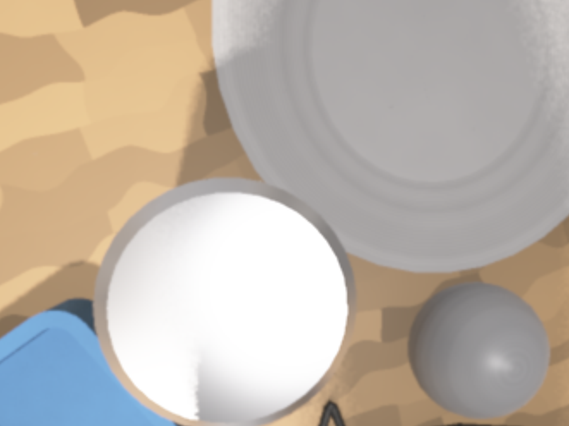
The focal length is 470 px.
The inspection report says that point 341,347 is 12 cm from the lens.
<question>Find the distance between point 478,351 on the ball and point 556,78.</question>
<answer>16.1 cm.</answer>
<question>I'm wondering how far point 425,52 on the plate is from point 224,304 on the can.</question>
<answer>19 cm.</answer>
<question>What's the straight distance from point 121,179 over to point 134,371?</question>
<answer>13.7 cm.</answer>
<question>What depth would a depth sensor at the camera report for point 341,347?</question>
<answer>12 cm.</answer>
